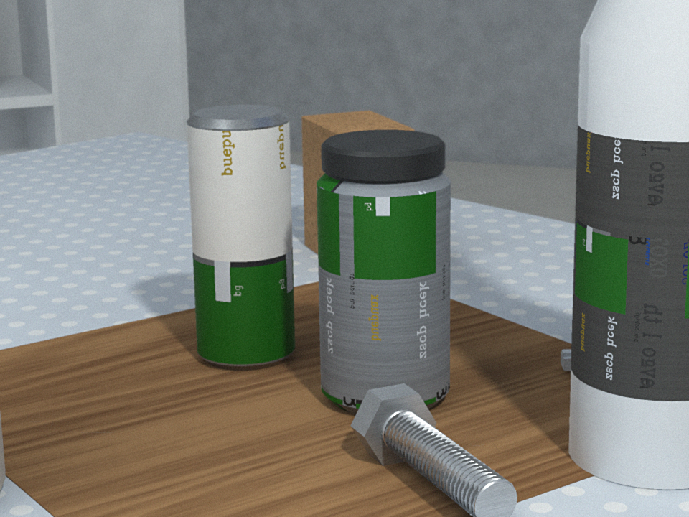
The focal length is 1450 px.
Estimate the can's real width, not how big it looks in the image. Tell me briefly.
0.052 m wide.
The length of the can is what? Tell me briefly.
I'd put the can at 0.139 m.
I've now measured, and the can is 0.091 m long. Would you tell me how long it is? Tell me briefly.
You said it's 0.091 m.
